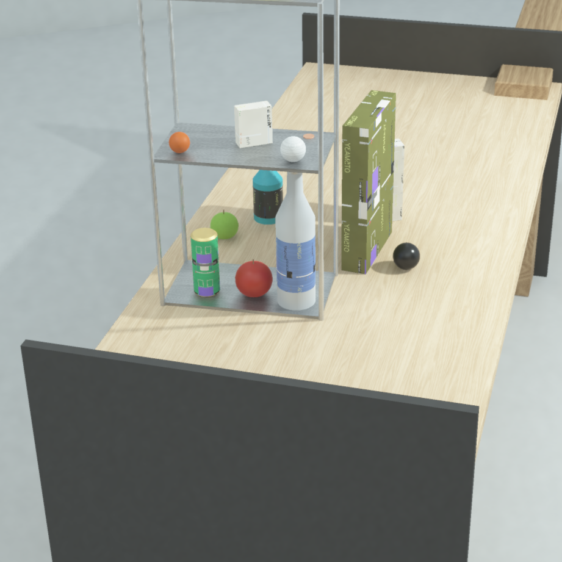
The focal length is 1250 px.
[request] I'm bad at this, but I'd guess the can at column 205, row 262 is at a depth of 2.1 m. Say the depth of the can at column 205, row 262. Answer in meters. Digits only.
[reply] 2.5
